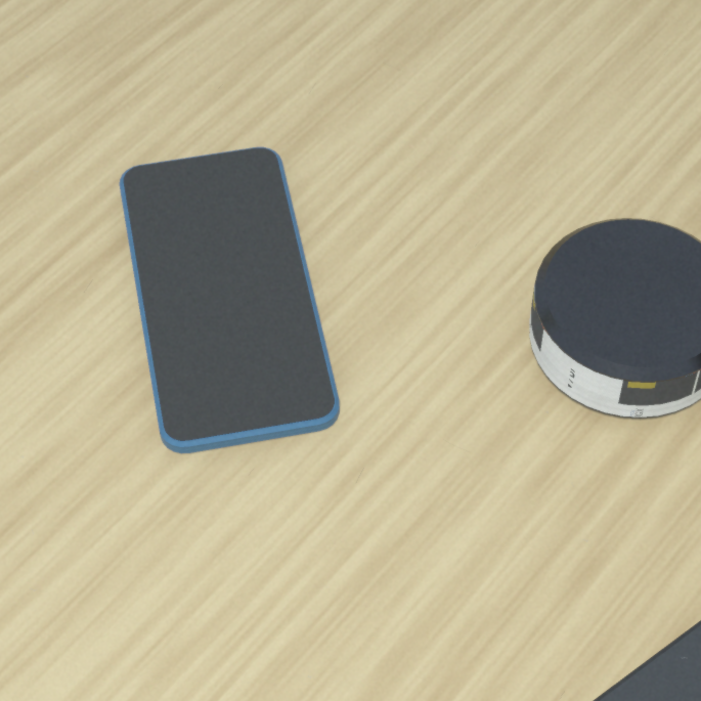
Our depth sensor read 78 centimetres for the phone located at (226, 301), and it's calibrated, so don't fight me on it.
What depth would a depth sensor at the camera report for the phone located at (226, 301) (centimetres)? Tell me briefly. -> 78 centimetres, going by the figure you gave.
